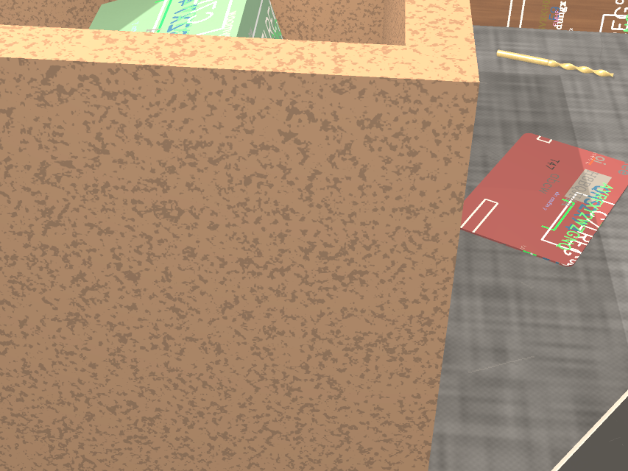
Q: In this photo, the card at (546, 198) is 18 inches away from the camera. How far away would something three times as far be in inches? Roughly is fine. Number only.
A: 54
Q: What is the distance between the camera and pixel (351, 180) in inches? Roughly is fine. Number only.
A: 8
